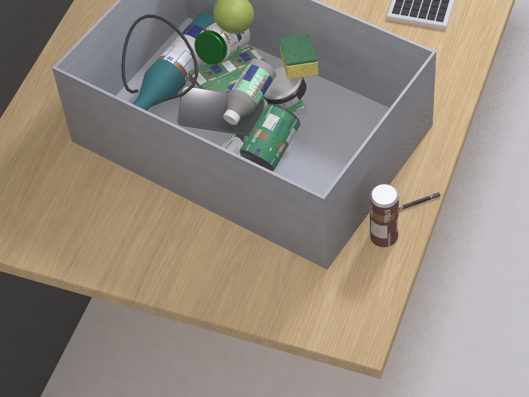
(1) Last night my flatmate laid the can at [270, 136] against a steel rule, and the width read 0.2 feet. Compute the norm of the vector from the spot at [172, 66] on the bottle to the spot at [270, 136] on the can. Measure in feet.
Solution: 0.9 feet
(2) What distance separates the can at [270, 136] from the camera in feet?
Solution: 7.3 feet
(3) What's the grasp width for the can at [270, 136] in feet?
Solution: 0.2 feet
